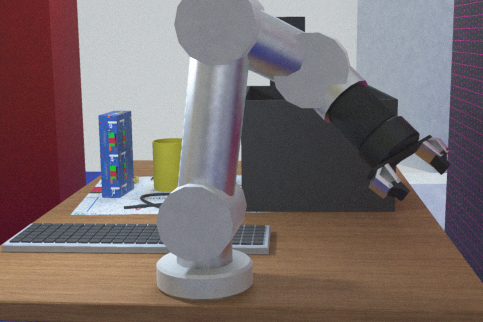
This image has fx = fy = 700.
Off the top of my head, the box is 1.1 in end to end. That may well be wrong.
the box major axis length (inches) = 7.4
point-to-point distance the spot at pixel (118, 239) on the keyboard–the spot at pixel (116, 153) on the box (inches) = 15
